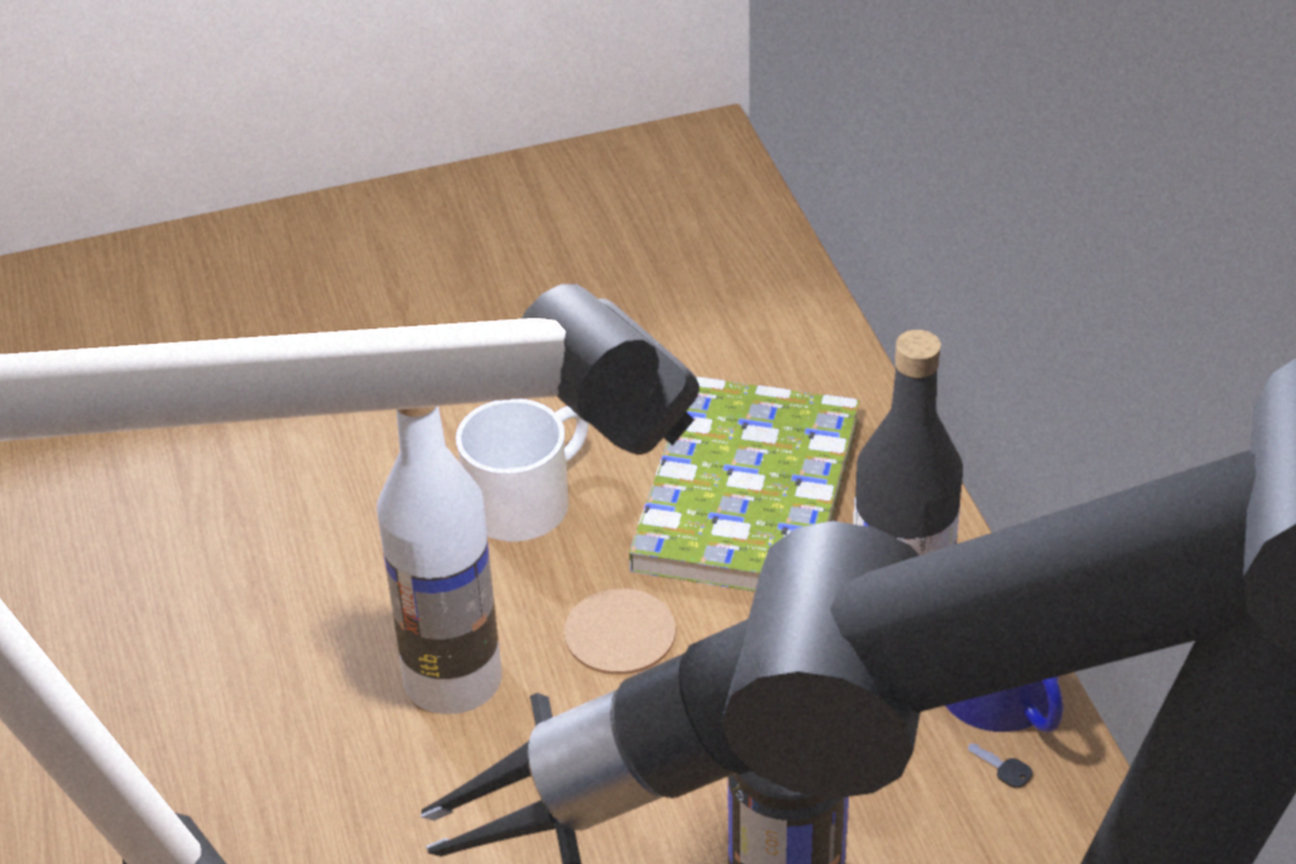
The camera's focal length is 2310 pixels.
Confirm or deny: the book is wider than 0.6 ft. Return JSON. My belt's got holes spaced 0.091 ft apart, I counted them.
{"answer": false}
